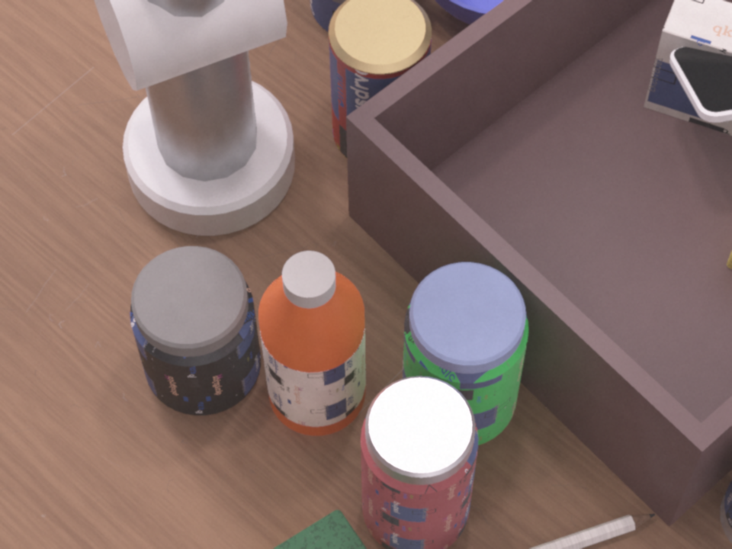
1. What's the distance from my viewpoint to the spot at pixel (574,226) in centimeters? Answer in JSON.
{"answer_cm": 114.1}
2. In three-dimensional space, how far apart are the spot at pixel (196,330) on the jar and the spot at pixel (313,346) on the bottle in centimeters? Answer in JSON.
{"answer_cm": 7.6}
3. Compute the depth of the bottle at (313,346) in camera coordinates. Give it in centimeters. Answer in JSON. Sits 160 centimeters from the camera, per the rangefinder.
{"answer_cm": 160}
